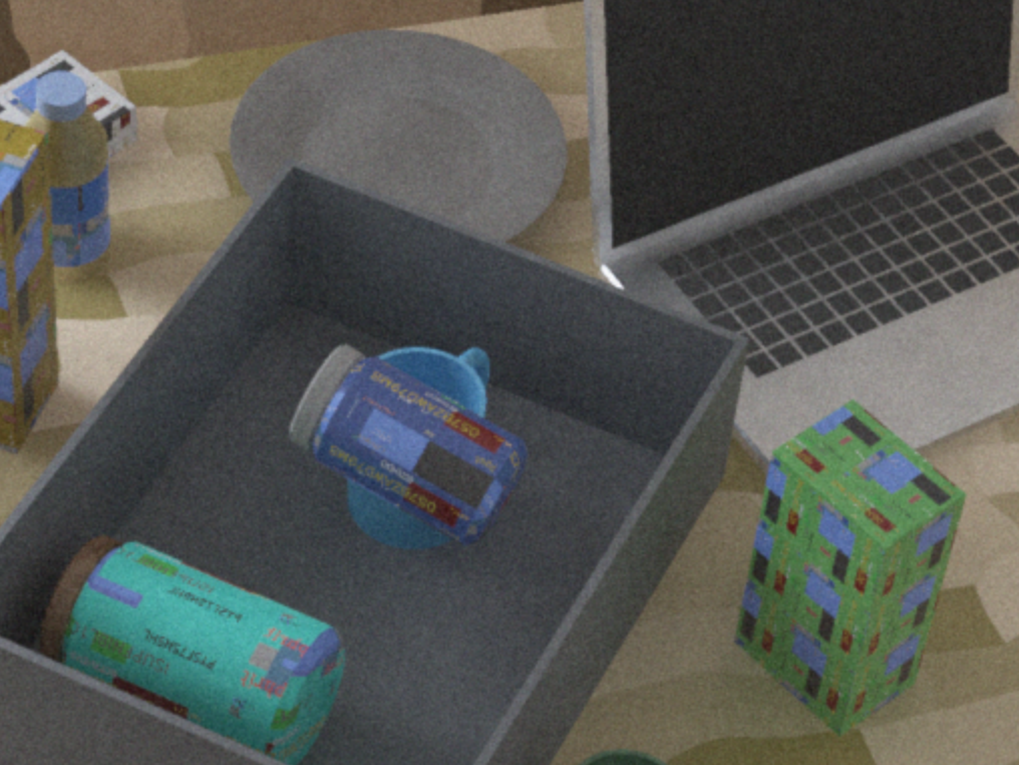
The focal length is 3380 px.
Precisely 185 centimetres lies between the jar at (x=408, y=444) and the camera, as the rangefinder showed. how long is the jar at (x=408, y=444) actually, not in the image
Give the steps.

Depth ≈ 185.0 cm (given)
Edge pixels: (310, 388), (507, 501)
Apparent size = √((507 − 310)² + (501 − 388)²) = 227 px
Physical size = depth × apparent size ÷ focal length = 185.0 × 227 ÷ 3380 = 12.4 cm
